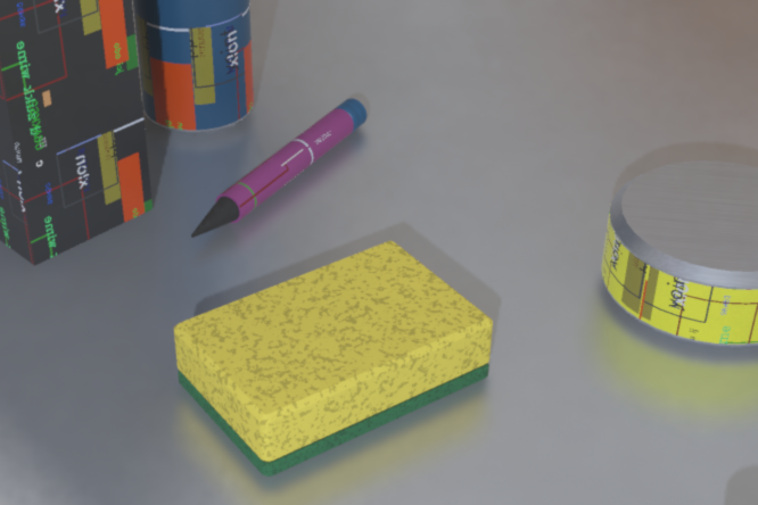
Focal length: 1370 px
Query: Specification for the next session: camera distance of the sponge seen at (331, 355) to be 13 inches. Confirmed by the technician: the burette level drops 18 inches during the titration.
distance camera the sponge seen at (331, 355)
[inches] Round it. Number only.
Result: 19
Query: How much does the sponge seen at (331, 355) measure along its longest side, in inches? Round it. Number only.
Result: 4
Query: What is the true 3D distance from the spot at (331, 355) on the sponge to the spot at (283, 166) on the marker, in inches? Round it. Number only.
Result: 6
